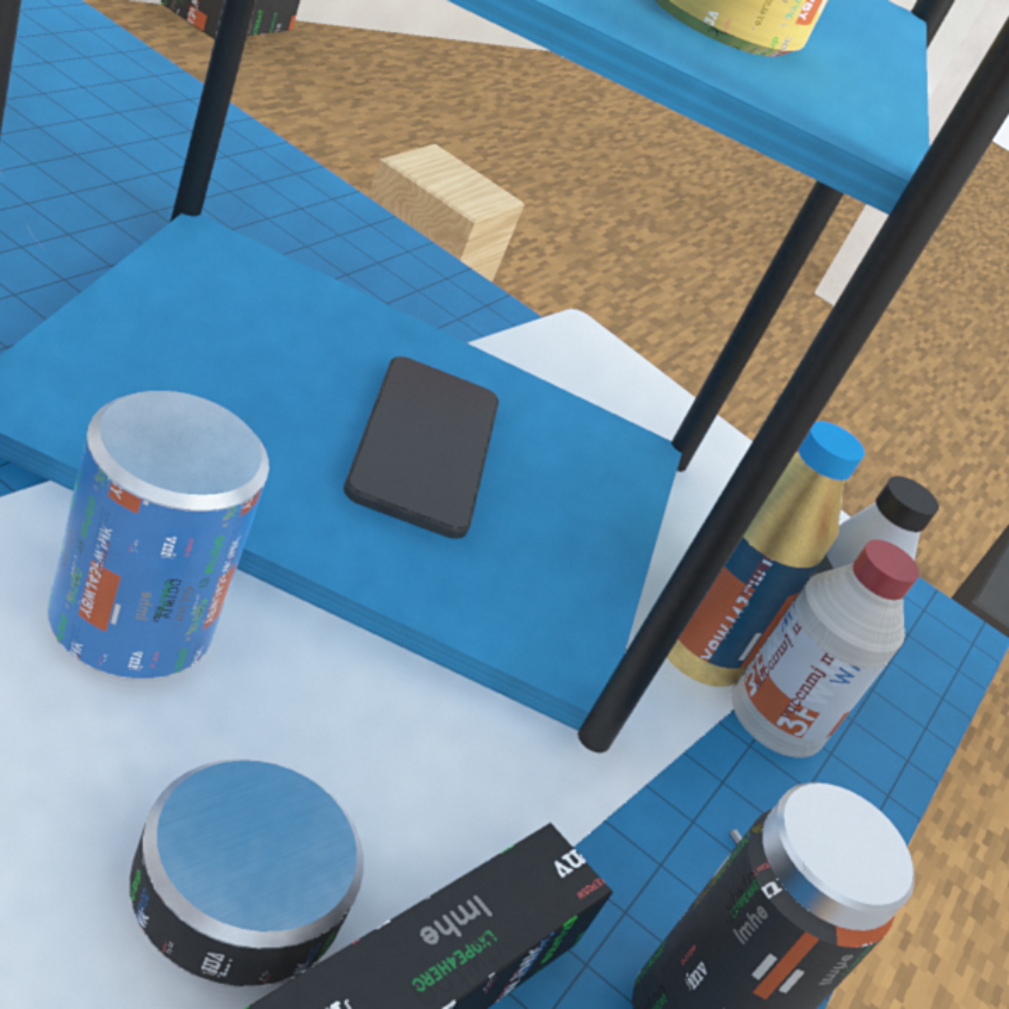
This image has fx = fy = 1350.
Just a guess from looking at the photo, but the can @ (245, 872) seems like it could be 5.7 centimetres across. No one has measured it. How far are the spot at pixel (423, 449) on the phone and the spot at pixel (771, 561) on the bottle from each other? 20.9 centimetres
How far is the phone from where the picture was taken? 76.5 centimetres
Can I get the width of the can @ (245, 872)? 8.1 centimetres
